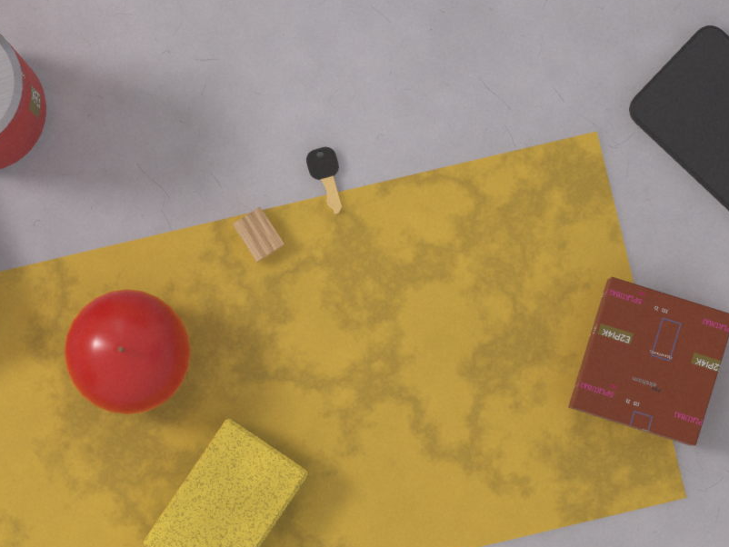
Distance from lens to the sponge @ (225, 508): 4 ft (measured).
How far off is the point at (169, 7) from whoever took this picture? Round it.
around 4 ft
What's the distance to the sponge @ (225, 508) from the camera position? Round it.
4 ft
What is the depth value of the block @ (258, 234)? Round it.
around 4 ft
